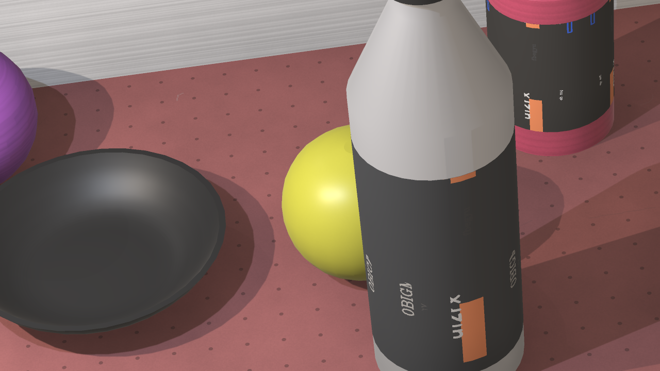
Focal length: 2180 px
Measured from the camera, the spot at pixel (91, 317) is 97.7 centimetres away.
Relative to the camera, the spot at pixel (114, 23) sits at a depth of 109.3 centimetres.
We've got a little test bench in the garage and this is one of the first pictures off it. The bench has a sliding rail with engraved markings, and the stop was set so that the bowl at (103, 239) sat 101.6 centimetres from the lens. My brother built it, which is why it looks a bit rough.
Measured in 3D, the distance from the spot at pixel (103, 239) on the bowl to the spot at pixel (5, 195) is 5.1 centimetres.
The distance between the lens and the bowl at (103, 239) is 101.6 centimetres.
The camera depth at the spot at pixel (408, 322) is 89.9 centimetres.
